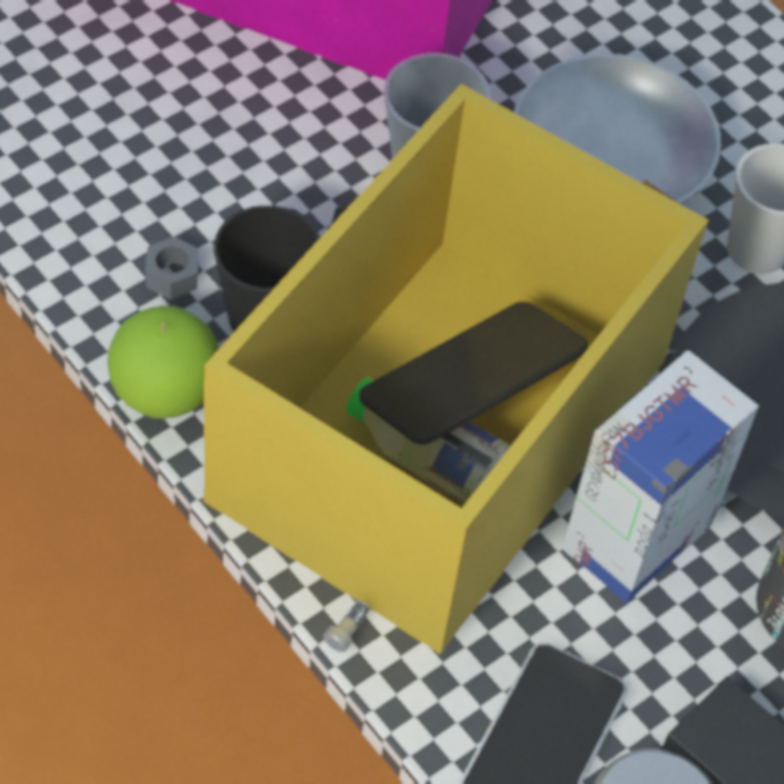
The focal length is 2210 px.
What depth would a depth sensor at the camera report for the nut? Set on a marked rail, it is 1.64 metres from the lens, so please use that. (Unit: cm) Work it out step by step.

Depth ≈ 164.0 cm (your figure)
So the depth is 164.0 cm.
